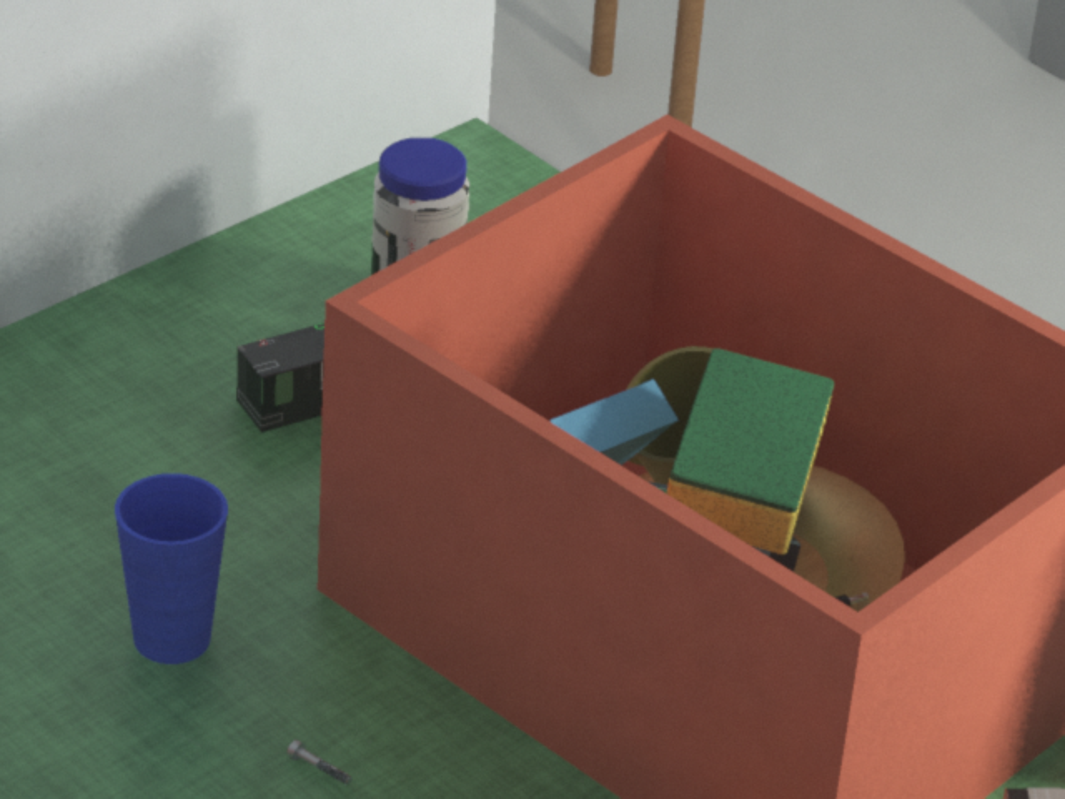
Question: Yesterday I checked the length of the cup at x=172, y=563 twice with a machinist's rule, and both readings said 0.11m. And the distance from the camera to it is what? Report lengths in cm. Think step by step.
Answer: Physical size = 11.0 cm (from the question)
Opposite edges: (171, 473), (171, 663)
Size in the image = 663 − 473 = 190 px
Focal length ≈ 3480 px
Distance = focal length × physical size ÷ size in the image = 3480 × 11.0 ÷ 190 = 201.5 cm
